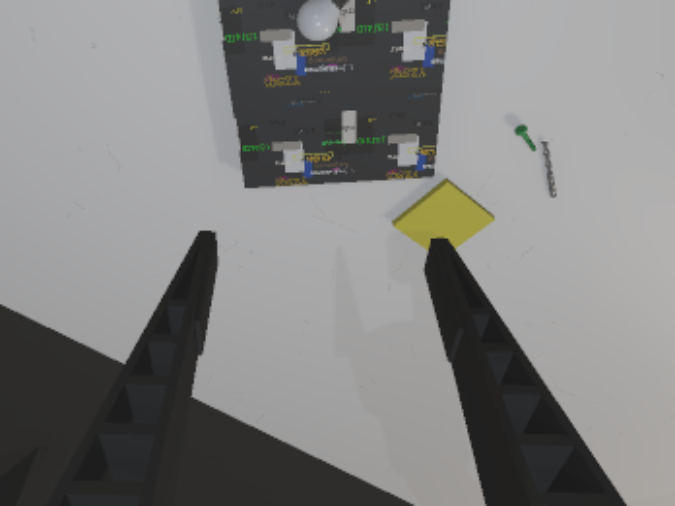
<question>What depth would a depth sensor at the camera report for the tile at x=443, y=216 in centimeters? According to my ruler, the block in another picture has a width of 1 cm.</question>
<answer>48.7 cm</answer>
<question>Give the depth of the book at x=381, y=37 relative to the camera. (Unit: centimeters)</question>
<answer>35.8 cm</answer>
